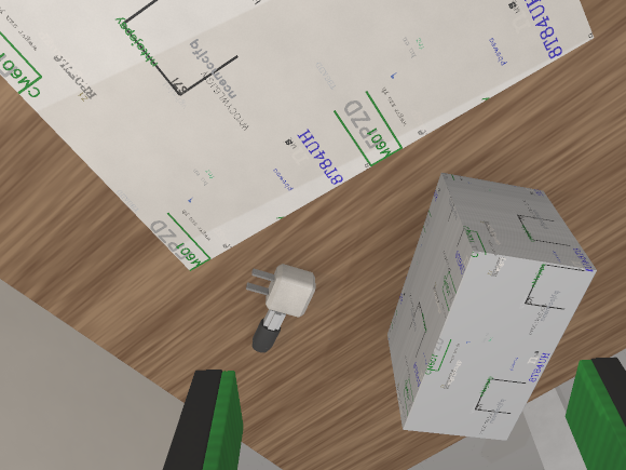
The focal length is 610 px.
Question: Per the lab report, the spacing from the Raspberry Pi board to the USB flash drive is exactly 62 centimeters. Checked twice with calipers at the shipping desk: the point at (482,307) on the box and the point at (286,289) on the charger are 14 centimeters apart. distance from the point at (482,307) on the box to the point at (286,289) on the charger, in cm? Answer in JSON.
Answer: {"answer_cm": 14}

